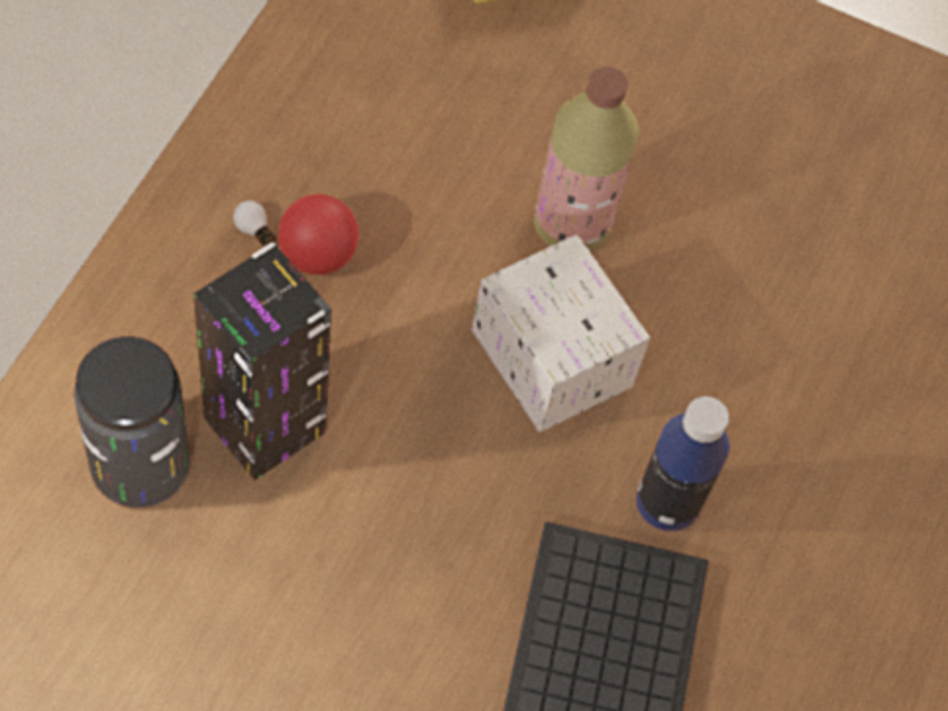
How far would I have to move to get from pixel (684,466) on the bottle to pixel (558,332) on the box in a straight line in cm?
15 centimeters
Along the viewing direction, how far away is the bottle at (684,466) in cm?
136 centimeters
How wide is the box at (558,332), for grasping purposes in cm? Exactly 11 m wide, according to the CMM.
About 11 centimeters, going by the photo. Is 11 m a typo?
